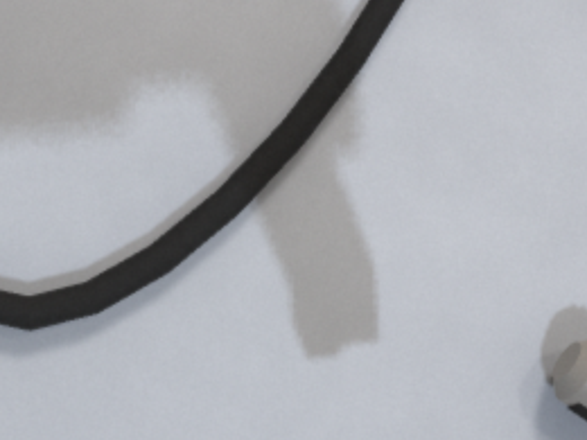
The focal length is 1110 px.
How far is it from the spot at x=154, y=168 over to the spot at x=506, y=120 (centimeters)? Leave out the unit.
8
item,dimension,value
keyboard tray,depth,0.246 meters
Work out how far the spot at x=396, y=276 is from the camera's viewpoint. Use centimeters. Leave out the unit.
23.3
